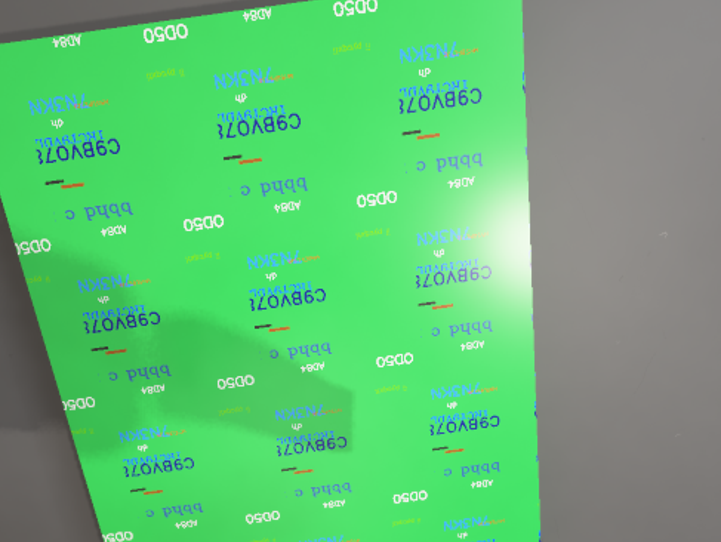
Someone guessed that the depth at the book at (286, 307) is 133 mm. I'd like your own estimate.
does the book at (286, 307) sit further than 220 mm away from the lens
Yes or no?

no

